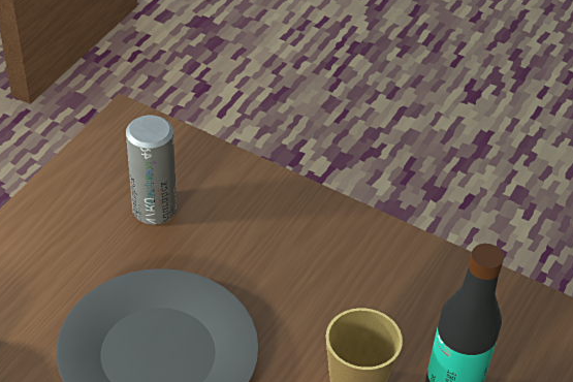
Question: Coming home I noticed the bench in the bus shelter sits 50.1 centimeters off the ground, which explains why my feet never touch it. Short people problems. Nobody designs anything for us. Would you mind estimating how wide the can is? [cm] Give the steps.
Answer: Depth ~ 136.8 cm
Opposite edges: (129, 171), (174, 168)
Size in pixels = sqrt((174 - 129)**2 + (171 - 168)**2) = 45 px
Focal length ~ 1200 px
Actual size = depth * size in pixels / focal length = 136.8 * 45 / 1200 = 5.1 cm
